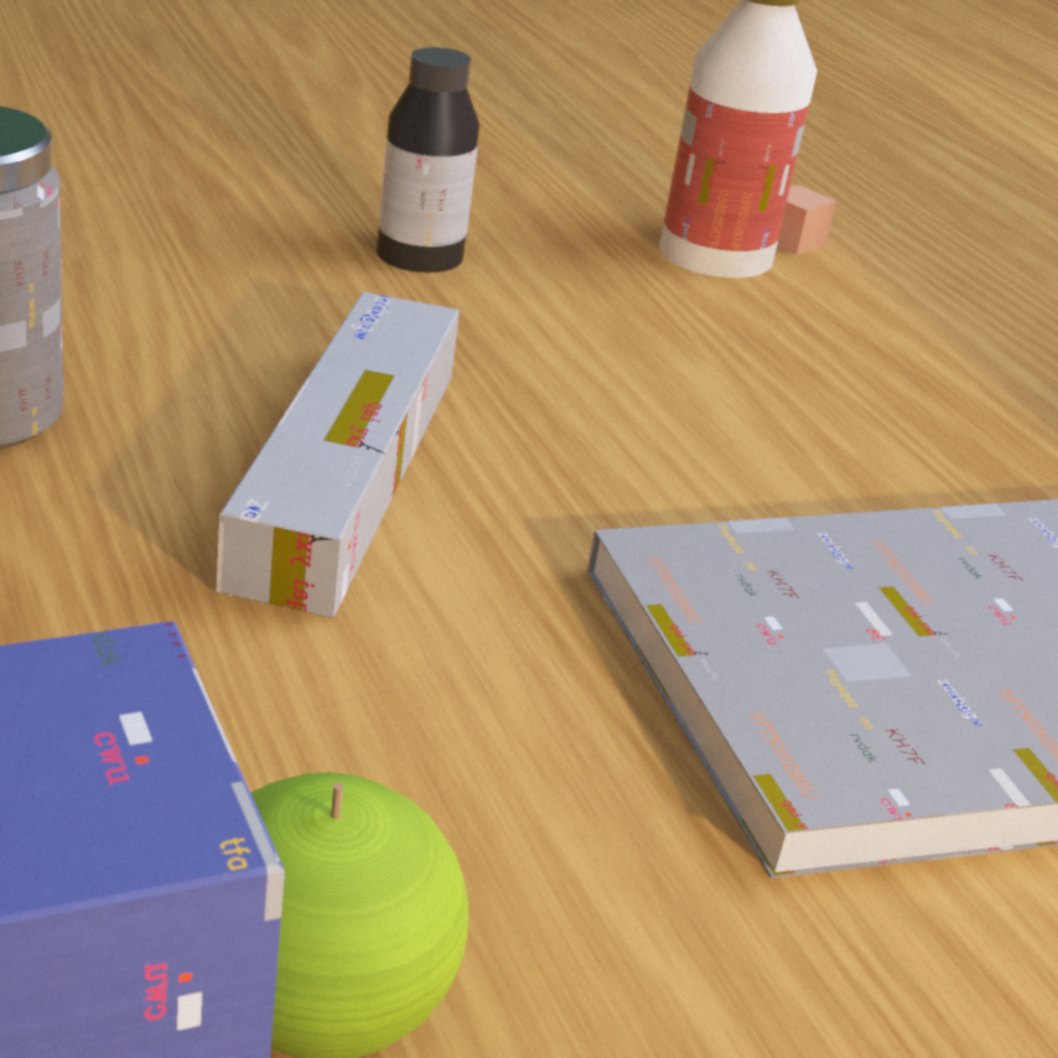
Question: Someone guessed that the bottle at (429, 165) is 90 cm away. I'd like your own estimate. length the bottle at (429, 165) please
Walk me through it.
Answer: Distance ≈ 87.4 cm
Opposite edges: (419, 272), (441, 48)
Size in pixels = √((441 - 419)² + (272 - 48)²) = 225 px
Focal length ≈ 1720 px
True size = distance × size in pixels / focal length = 87.4 × 225 / 1720 = 11.4 cm
